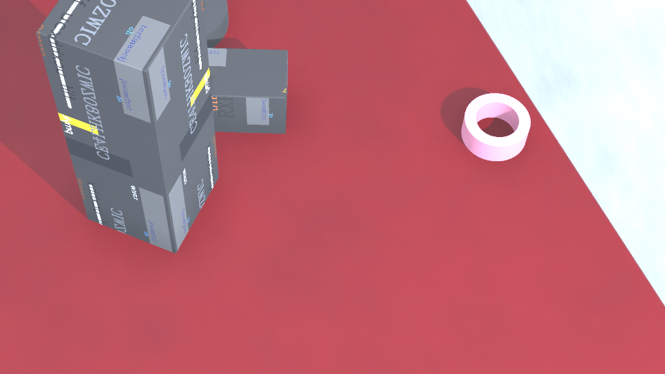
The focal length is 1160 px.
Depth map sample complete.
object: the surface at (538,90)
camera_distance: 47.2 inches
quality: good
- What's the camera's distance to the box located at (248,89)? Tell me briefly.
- Seen from the camera, the box located at (248,89) lies at a depth of 33 inches.
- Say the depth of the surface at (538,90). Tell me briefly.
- Seen from the camera, the surface at (538,90) lies at a depth of 47.2 inches.
